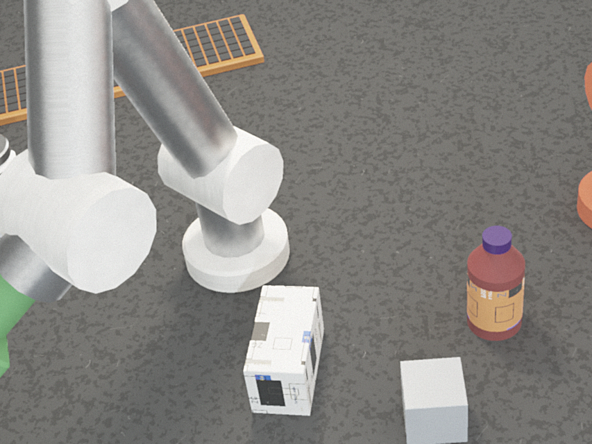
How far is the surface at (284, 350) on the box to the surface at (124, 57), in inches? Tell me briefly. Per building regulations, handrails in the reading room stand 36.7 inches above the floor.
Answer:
Looks like 13.3 inches.
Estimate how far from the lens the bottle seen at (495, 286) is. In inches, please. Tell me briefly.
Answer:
Depth: 43.5 inches.
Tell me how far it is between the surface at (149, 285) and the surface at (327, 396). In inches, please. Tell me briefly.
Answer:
Around 11.1 inches, point to point.
